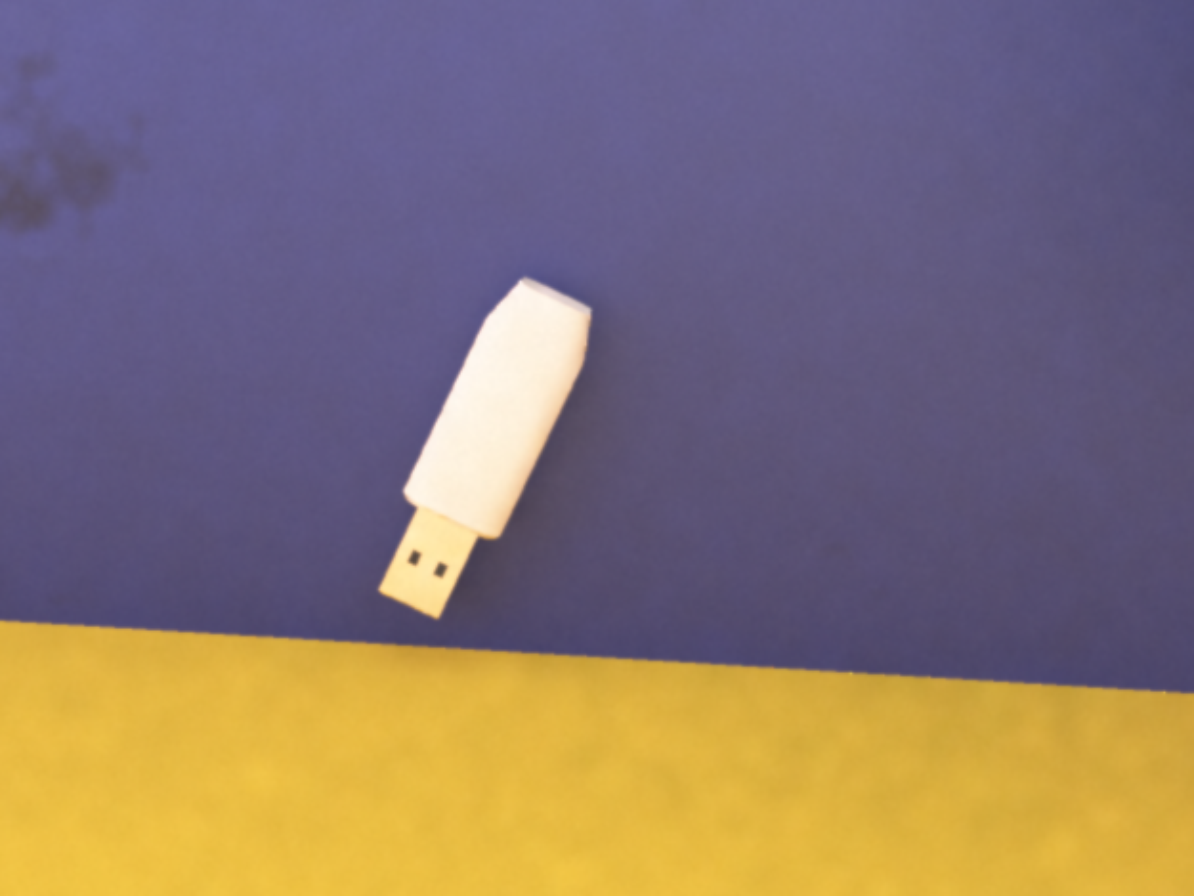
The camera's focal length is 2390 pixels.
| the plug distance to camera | 28.9 cm. |
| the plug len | 4.3 cm. |
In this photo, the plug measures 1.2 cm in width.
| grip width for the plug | 1.2 cm. |
